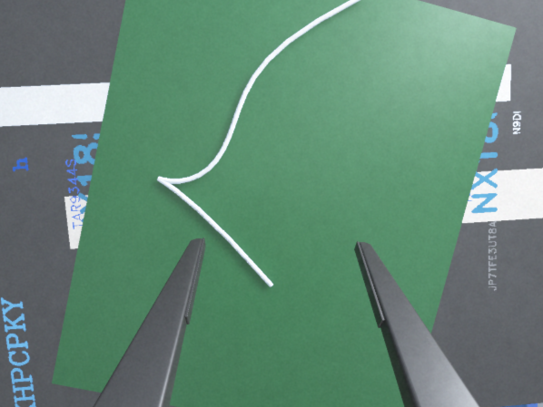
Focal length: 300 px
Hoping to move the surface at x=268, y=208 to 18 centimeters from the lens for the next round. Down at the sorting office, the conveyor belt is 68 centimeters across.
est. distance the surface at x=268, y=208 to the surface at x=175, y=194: 7 centimeters
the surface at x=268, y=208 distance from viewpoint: 23 centimeters
